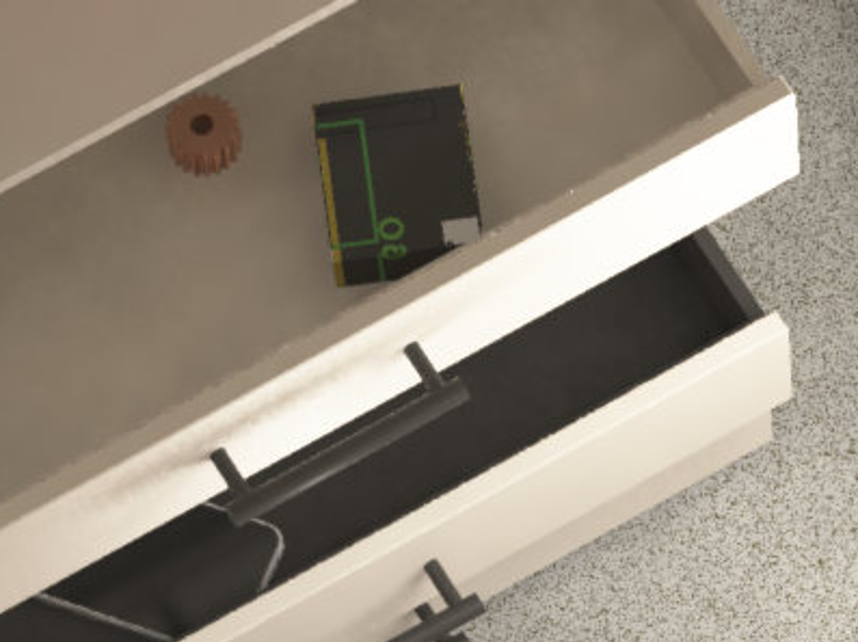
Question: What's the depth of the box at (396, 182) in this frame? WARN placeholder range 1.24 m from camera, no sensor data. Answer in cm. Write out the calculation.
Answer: True size ≈ 6.7 cm
Edge pixels: (325, 196), (473, 175)
Size in pixels = √((473 - 325)² + (196 - 175)²) = 149 px
Focal length ≈ 7710 px
Depth = focal length × true size / size in pixels = 7710 × 6.7 / 149 = 346.7 cm
